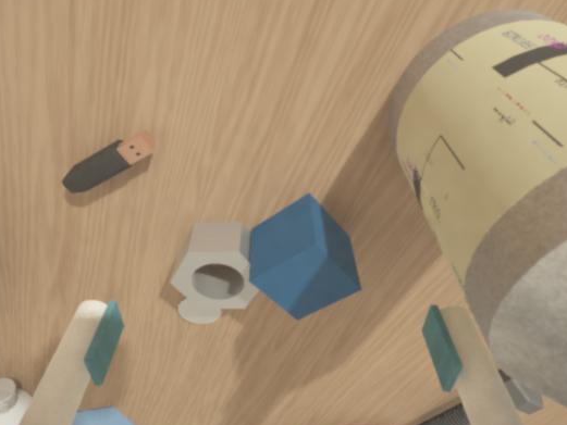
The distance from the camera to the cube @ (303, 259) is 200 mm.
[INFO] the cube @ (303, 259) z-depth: 200 mm
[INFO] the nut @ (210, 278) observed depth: 254 mm
